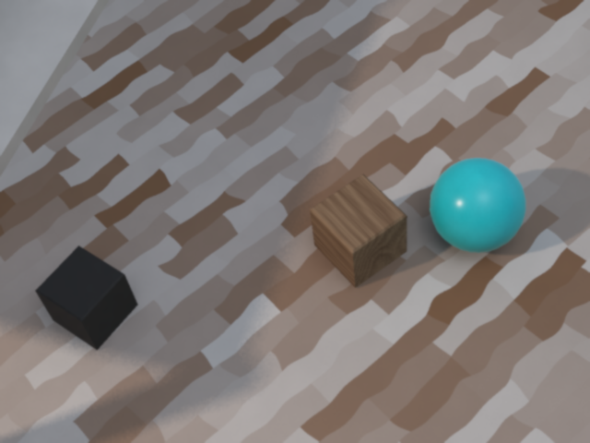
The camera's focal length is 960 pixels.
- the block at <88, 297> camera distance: 45.1cm
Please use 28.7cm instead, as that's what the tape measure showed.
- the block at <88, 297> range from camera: 28.7cm
